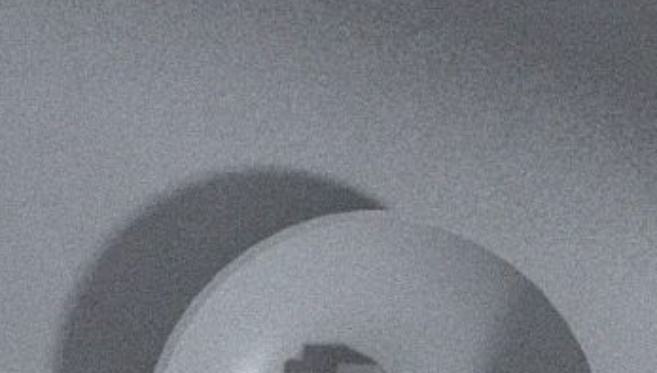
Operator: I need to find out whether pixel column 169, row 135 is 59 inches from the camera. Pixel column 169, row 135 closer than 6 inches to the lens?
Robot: No
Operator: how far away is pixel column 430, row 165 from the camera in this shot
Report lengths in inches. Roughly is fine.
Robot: 9 inches
